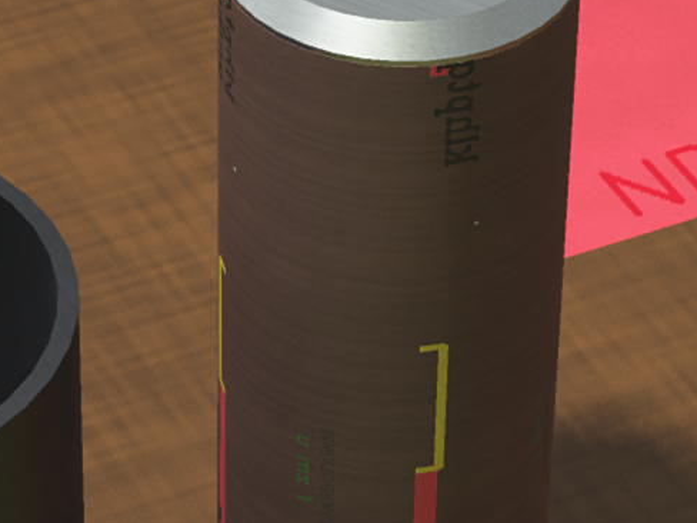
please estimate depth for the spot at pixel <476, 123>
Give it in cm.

About 64.6 cm

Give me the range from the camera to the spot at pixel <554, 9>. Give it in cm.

About 64.6 cm

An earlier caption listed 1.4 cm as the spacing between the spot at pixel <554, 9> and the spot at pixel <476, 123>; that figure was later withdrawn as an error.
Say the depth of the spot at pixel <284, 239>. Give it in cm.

About 66.3 cm

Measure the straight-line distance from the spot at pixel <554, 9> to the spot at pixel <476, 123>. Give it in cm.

About 2 cm

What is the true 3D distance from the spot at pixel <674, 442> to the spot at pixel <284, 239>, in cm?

About 13.2 cm

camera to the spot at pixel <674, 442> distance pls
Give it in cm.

About 77.2 cm

